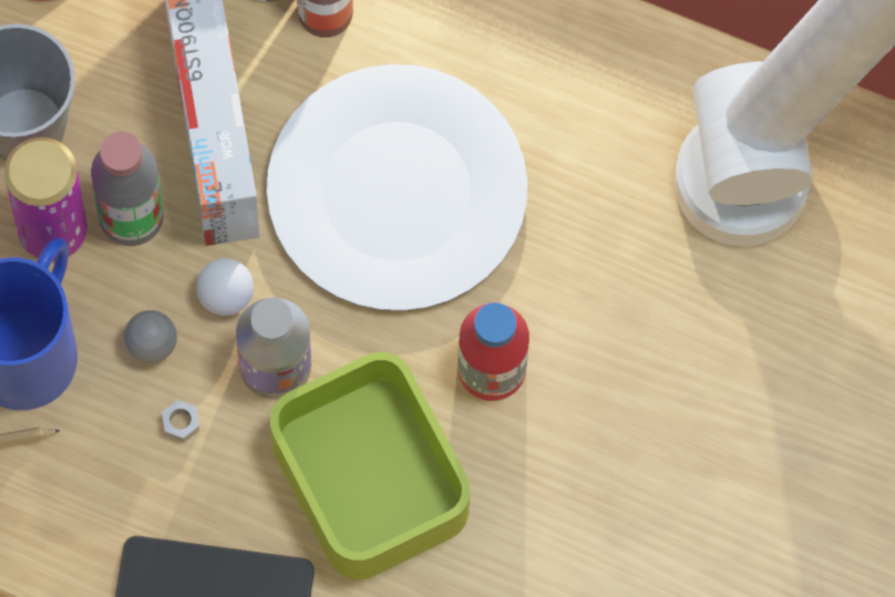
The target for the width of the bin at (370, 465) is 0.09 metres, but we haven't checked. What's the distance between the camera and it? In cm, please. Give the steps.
Real size ~ 11.7 cm
Opposite edges: (298, 501), (441, 429)
Apparent size = sqrt((441 - 298)**2 + (501 - 429)**2) = 160 px
Focal length ~ 4460 px
Distance from the camera = focal length * real size / apparent size = 4460 * 11.7 / 160 = 326.1 cm
